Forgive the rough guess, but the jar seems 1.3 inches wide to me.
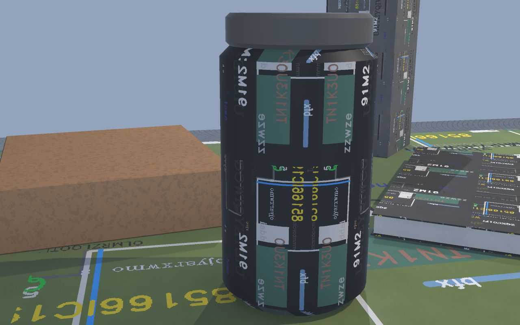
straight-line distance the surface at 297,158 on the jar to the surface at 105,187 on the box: 6.1 inches
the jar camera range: 9.9 inches
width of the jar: 2.8 inches
